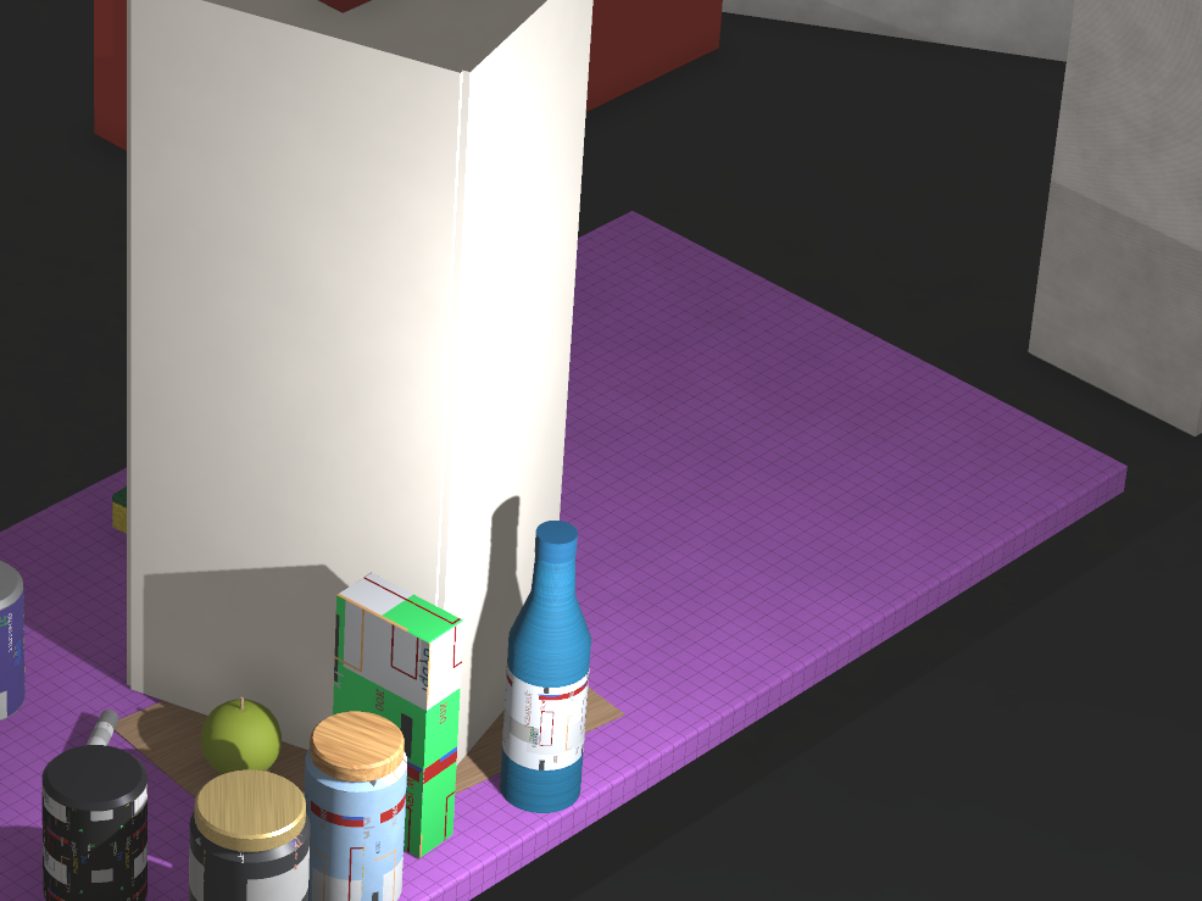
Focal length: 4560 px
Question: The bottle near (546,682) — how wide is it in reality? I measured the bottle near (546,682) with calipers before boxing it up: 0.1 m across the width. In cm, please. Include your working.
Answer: Physical size = 10.0 cm (from the question)
There's nothing to calculate: the width is 10.0 cm.
